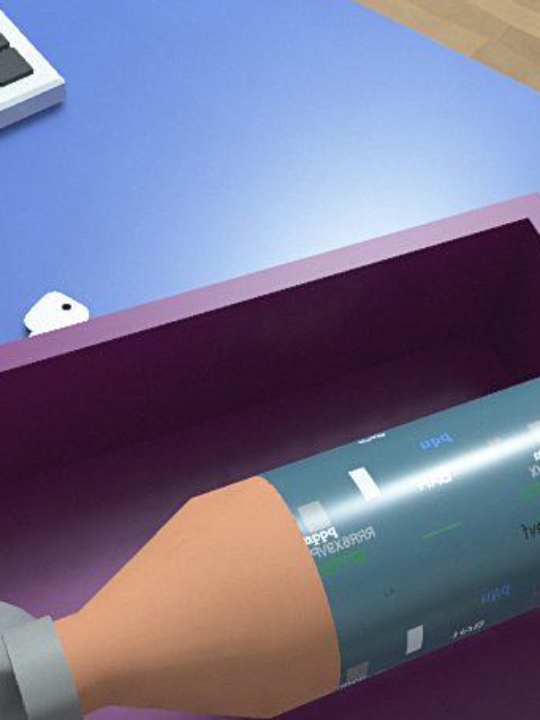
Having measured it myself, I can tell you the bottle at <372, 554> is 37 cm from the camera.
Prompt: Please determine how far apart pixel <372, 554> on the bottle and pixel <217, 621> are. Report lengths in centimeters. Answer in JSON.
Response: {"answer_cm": 5}

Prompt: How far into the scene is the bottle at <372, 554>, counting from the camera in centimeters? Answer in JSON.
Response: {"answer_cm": 37}

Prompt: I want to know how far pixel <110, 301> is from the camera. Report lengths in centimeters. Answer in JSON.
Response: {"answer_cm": 55.6}

